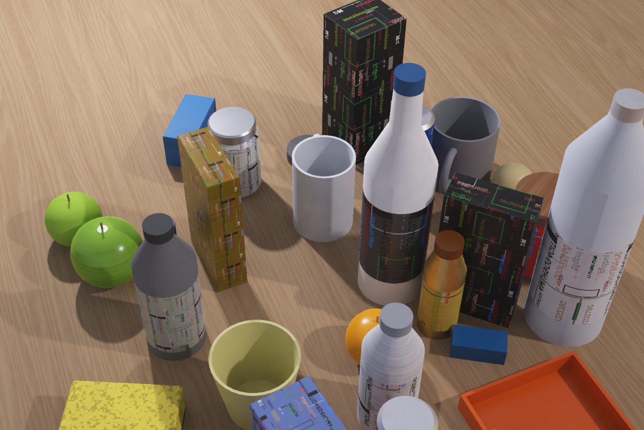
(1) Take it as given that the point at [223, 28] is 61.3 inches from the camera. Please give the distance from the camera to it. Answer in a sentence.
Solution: The stated value is 61.3 inches.
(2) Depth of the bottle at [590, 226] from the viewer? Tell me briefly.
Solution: 37.7 inches.
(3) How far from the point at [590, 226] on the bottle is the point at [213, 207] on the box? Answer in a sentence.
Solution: It comes to 16.3 inches.
